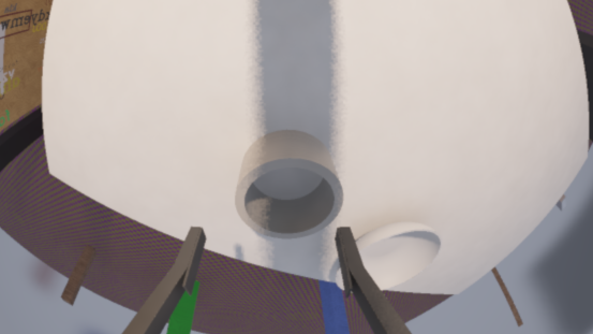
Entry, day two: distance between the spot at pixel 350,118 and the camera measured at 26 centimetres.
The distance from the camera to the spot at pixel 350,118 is 26 centimetres.
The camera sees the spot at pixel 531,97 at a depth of 24 centimetres.
